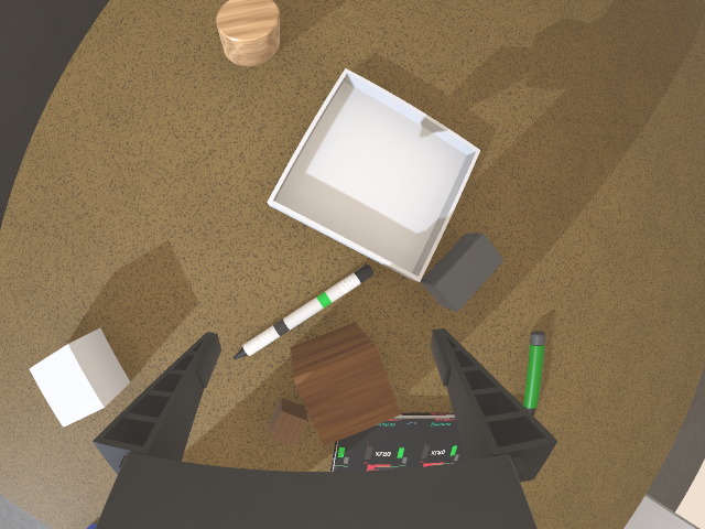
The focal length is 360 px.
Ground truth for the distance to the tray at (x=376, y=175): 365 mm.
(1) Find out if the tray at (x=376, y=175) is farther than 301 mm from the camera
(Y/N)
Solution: Y.
